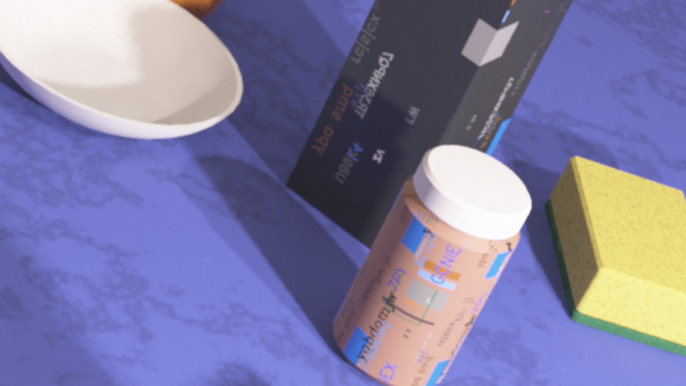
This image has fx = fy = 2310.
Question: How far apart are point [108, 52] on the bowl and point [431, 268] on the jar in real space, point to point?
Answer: roughly 27.4 centimetres

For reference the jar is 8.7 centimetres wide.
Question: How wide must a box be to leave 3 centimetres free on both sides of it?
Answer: 14.7 centimetres

